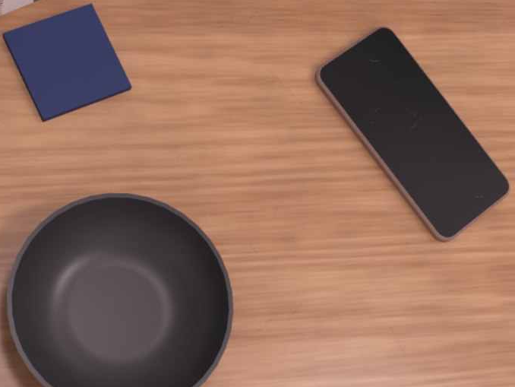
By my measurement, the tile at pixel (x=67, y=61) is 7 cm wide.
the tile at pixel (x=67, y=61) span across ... 7 cm.
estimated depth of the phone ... 83 cm.
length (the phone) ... 16 cm.
